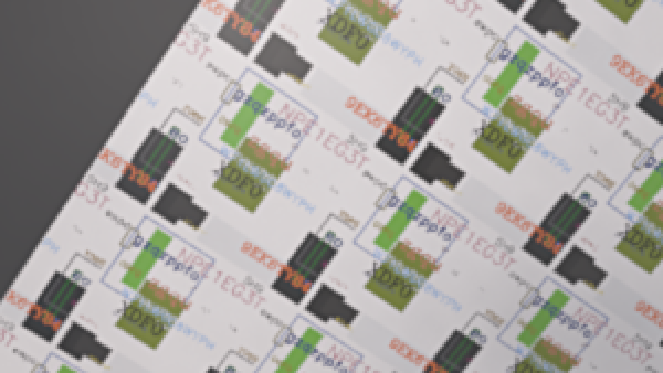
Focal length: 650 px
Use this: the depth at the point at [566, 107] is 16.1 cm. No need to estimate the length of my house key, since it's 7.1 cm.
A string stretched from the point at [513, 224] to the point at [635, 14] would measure 6.3 cm.
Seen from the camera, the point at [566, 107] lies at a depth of 16.1 cm.
